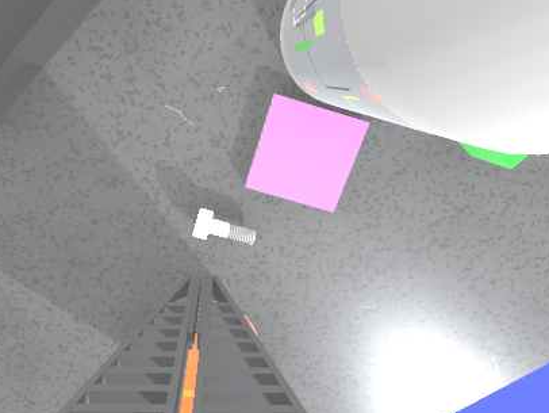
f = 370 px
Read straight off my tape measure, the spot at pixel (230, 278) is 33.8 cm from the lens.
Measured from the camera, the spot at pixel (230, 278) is 33.8 cm away.
